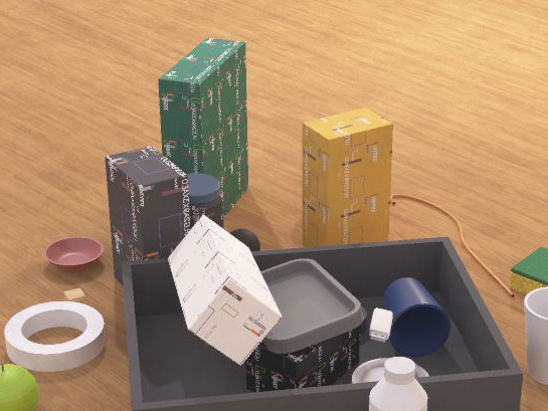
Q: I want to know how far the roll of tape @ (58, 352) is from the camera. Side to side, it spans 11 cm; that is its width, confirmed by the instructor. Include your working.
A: Real span ≈ 11.0 cm (as stated)
Endpoints: (6, 342), (104, 330)
Apparent span = √((104 - 6)² + (342 - 330)²) = 99 px
Focal length ≈ 1280 px
Distance = focal length × real span / apparent span = 1280 × 11.0 / 99 = 142.2 cm
